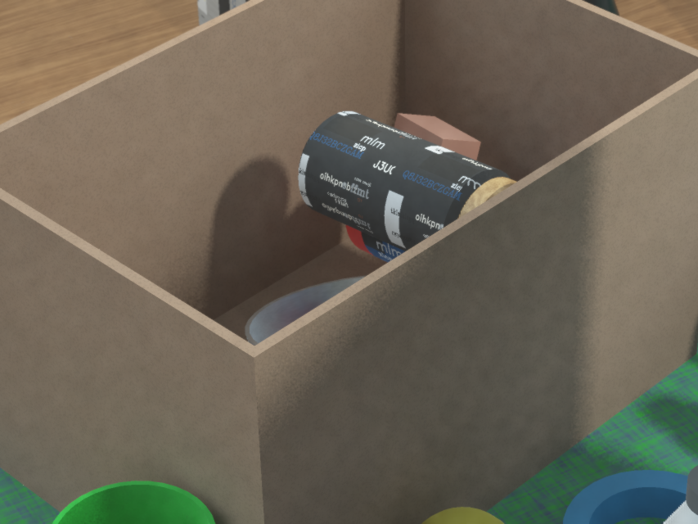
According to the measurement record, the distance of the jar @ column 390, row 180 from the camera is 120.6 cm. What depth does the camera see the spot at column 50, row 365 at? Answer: about 114.8 cm
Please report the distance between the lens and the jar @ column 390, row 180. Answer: 120.6 cm
